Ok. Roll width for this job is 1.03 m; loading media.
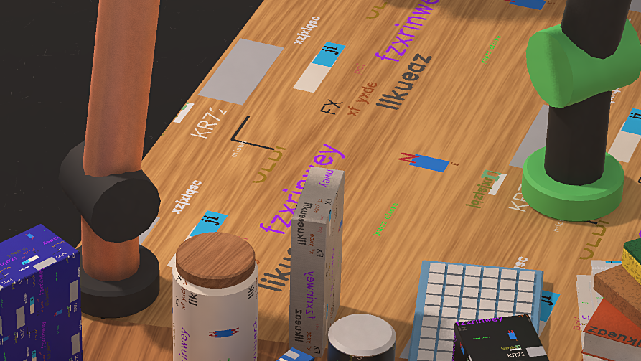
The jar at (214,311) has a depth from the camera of 2.83 m.
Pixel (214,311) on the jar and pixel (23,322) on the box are 0.19 m apart.
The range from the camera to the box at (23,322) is 2.79 m.
